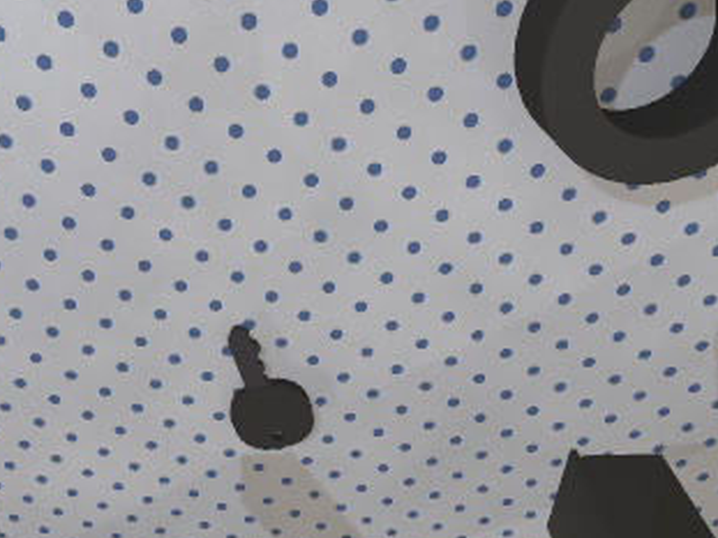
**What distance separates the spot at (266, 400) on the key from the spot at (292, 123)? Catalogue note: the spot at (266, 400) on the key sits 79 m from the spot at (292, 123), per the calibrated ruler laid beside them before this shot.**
I think there's been a mix-up: it looks like 79 millimetres, not 79 m.

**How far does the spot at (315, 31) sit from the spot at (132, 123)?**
46 millimetres

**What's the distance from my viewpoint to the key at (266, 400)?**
204 millimetres

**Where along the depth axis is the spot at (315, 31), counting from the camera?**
160 millimetres

